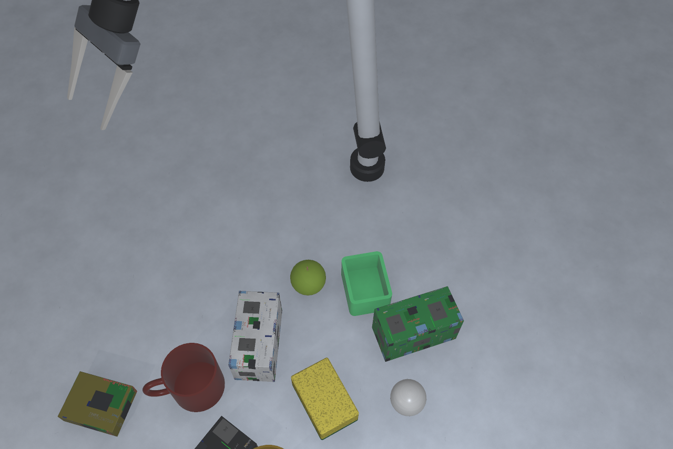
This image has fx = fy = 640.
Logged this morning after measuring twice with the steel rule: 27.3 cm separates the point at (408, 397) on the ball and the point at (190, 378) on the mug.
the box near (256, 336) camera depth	77.4 cm
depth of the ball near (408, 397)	75.1 cm
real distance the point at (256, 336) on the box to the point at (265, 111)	41.1 cm
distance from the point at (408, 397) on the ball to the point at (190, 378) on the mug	27.3 cm
